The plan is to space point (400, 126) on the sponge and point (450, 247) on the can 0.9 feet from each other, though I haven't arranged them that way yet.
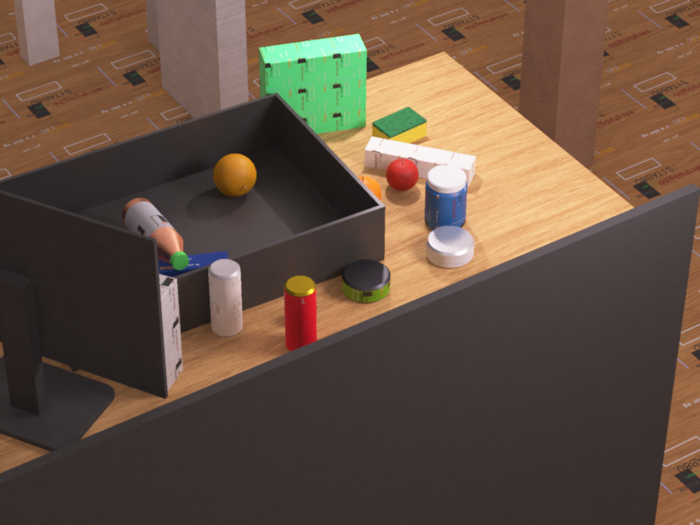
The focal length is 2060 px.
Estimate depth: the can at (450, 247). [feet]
11.9 feet.
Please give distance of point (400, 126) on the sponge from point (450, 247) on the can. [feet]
1.2 feet.
